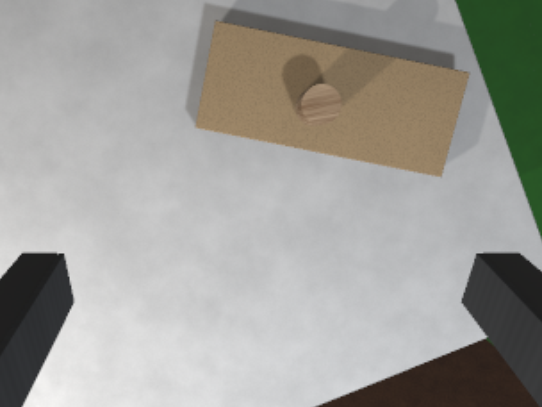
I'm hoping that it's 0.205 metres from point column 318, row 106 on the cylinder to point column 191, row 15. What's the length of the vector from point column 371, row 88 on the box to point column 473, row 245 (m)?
0.207

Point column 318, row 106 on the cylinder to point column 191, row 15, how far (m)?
0.164

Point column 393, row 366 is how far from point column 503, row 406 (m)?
0.28

